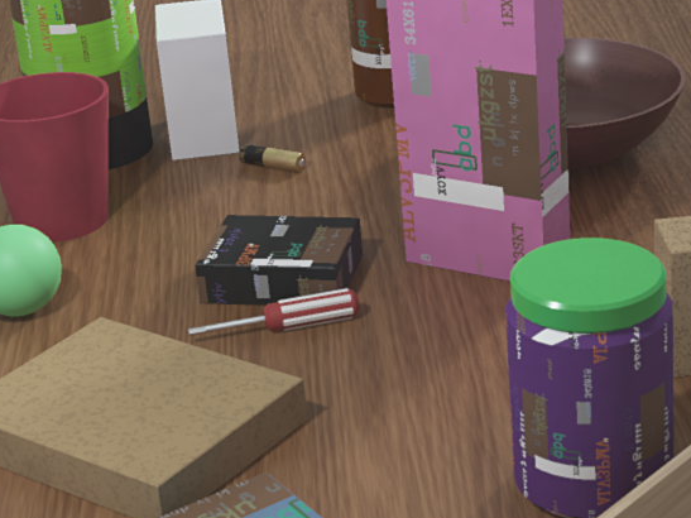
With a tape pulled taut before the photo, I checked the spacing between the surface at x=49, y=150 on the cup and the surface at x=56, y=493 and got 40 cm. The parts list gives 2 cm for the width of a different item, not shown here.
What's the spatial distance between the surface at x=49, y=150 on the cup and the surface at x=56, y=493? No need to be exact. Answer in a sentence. No need to estimate: it's 40 cm.
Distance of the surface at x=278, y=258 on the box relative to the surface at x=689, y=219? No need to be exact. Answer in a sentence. I get 34 cm.
